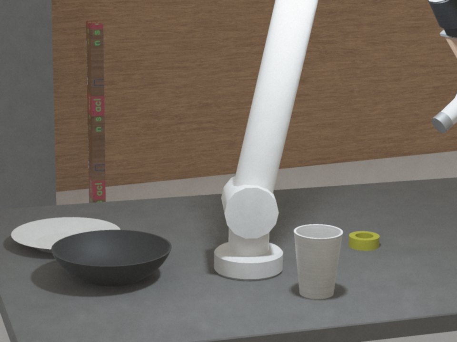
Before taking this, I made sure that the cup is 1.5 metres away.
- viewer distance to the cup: 1.5 metres
